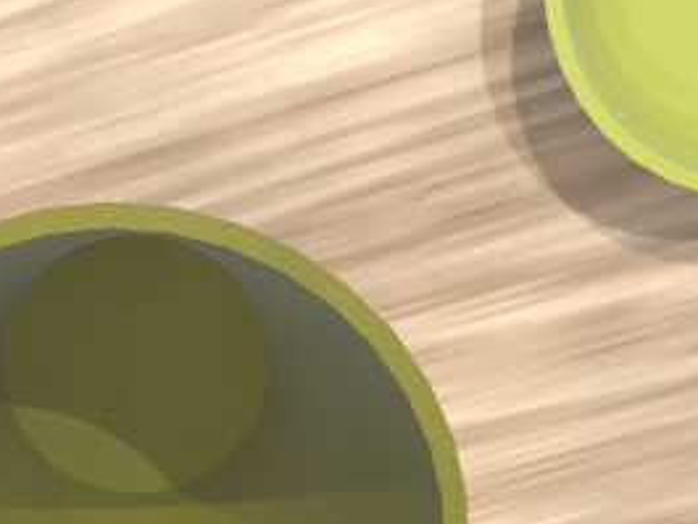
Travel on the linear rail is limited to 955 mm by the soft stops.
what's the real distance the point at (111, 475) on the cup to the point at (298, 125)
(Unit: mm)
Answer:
82
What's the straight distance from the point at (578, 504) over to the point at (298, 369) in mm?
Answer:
82
